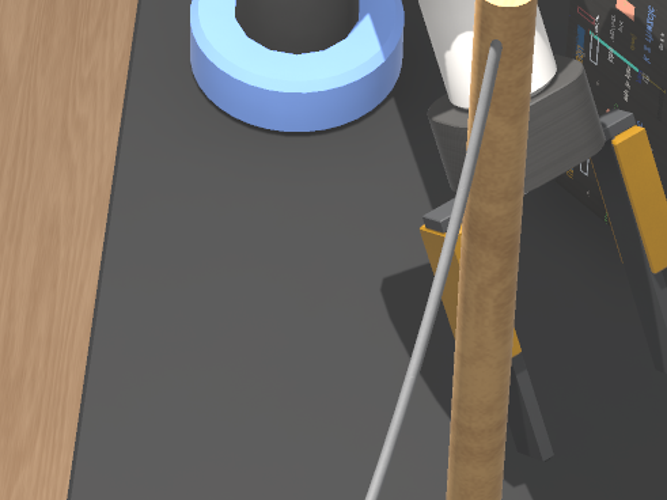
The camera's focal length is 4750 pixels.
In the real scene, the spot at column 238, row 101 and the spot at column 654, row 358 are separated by 0.3 m, point to point.
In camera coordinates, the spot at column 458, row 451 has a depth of 2 m.
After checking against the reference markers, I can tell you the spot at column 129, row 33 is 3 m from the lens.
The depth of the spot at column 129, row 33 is 3 m.
